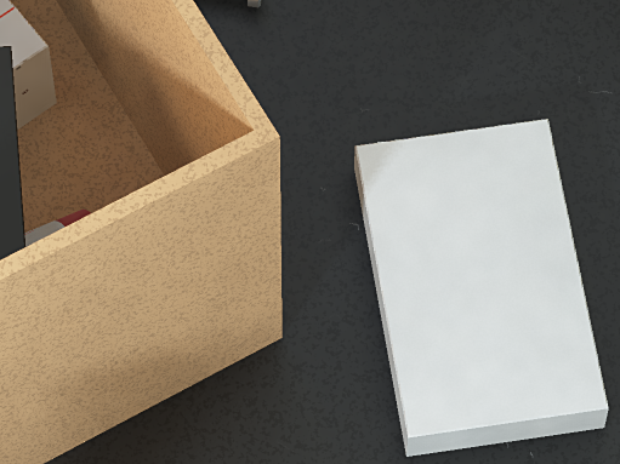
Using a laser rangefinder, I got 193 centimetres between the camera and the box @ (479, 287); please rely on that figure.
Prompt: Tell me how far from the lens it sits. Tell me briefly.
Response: 193 centimetres, as you mentioned.

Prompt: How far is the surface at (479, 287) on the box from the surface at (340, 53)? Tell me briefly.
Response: 18 centimetres

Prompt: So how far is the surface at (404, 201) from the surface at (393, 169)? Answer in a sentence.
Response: It comes to 2 centimetres.

